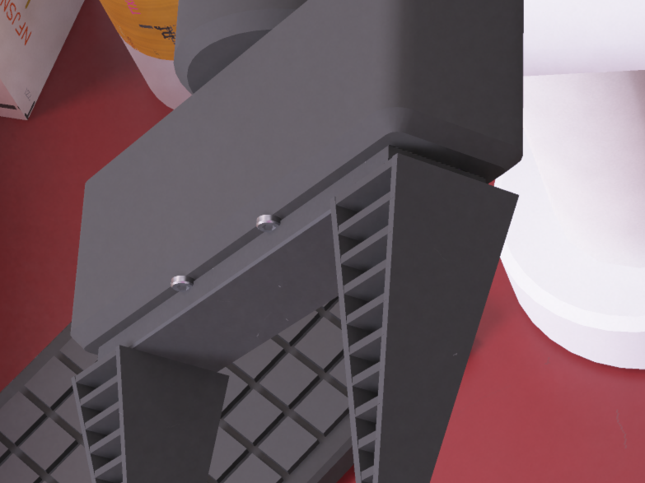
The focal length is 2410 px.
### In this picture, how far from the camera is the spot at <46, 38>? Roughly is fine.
1.02 m

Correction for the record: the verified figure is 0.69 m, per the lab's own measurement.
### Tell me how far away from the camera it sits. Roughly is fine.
0.69 m

